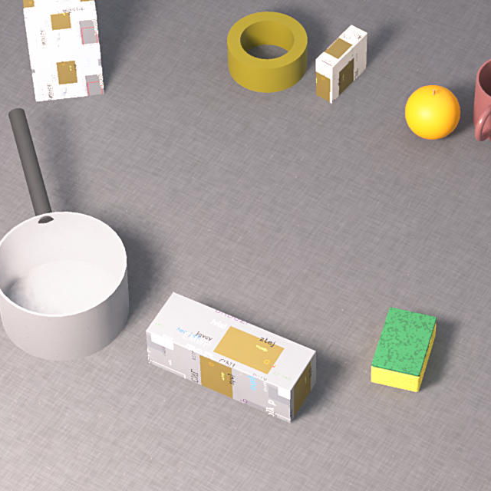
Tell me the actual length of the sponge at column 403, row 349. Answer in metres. 0.1 m.
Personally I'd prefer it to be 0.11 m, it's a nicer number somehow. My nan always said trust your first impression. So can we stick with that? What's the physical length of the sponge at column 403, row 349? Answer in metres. 0.1 m.
